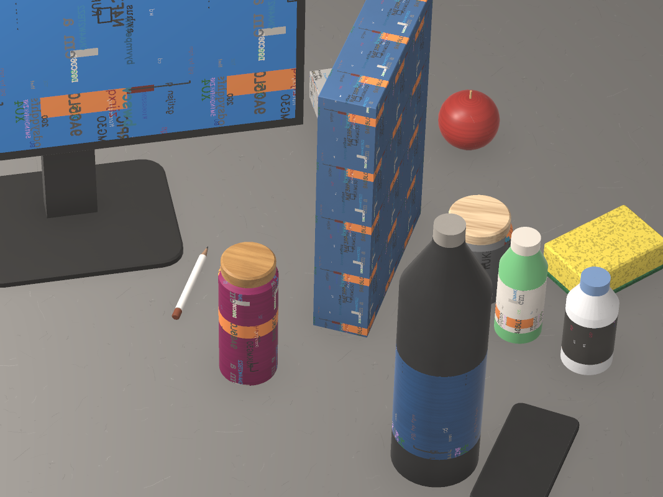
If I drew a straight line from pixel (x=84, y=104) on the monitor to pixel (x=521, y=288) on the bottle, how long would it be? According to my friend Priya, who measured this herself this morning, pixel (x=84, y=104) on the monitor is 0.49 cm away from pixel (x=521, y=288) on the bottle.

Roughly 0.49 meters. The 0.49 cm figure must have the wrong number or unit.

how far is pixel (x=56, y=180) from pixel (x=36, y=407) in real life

I get 0.28 meters.

